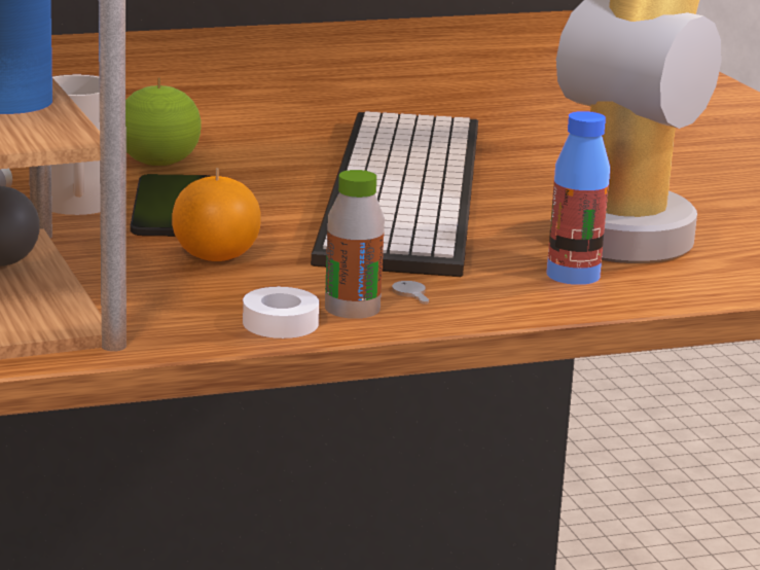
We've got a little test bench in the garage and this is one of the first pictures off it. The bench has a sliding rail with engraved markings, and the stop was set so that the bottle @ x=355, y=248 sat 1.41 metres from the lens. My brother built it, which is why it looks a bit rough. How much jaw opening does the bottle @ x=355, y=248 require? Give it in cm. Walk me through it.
Depth = 141.0 cm (given)
Edge pixels: (327, 243), (383, 245)
Span in pixels = sqrt((383 - 327)^2 + (245 - 243)^2) = 56 px
Focal length ≈ 1810 px
True span = depth * span in pixels / focal length = 141.0 * 56 / 1810 = 4.4 cm
